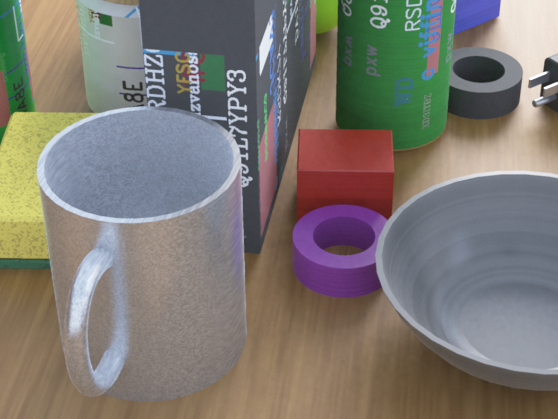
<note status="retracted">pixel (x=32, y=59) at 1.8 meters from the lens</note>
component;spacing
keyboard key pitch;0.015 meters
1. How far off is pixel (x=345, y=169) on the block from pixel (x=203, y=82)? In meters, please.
0.099
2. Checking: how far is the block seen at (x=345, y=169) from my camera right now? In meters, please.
0.678
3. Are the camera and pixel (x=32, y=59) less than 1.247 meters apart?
yes
